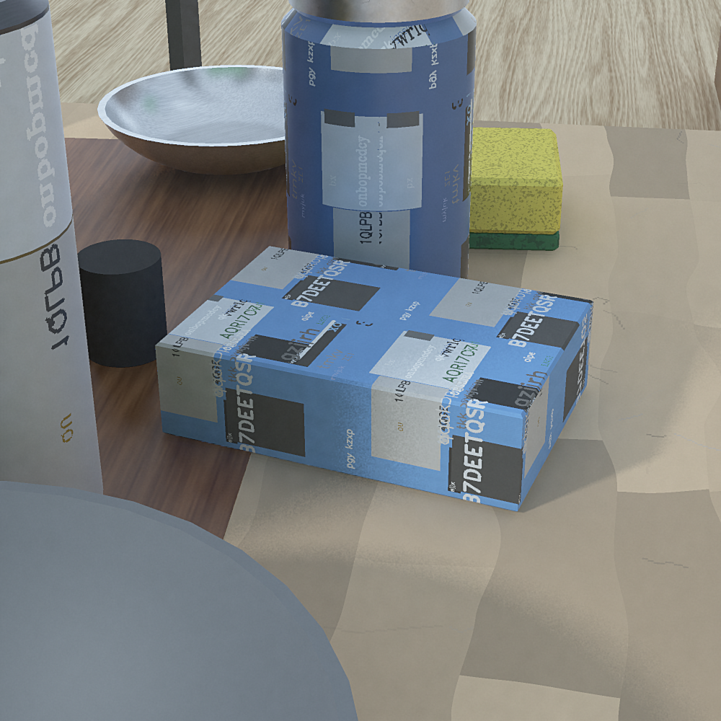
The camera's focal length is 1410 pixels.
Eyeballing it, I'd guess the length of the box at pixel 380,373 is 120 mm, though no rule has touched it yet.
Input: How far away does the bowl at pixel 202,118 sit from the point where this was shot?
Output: 614 mm
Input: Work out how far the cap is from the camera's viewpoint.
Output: 417 mm
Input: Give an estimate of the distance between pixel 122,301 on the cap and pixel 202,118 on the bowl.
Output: 216 mm
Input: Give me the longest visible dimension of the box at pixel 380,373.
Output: 117 mm
